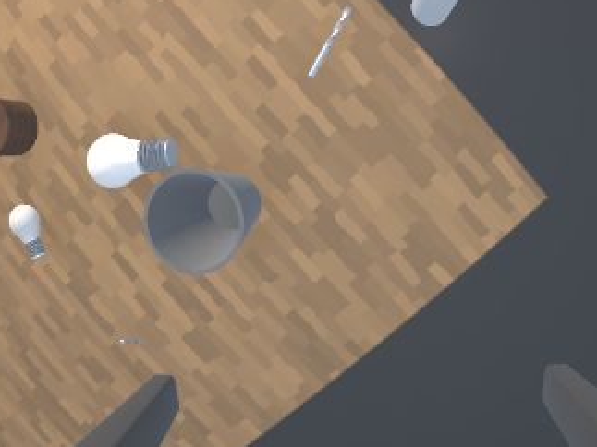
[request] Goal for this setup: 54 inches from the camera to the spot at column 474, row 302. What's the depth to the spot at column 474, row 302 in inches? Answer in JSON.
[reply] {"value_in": 48.2}
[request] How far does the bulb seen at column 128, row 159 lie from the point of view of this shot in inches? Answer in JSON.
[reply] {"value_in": 16.1}
